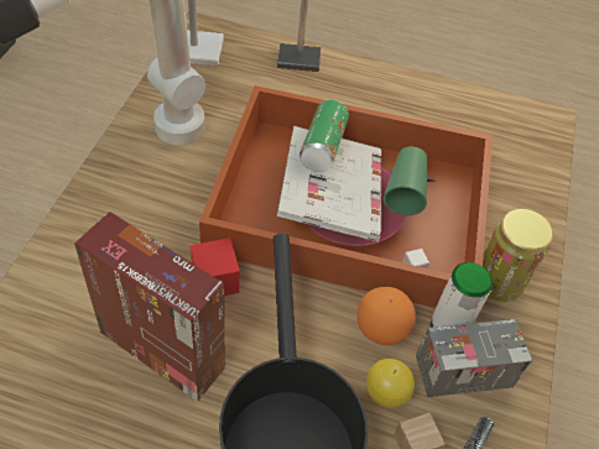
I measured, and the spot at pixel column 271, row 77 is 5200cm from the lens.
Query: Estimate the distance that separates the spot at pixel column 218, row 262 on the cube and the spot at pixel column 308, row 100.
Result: 34.4cm
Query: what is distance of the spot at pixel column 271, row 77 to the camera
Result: That 5200cm doesn't fit this picture. I'd estimate 130.7cm.
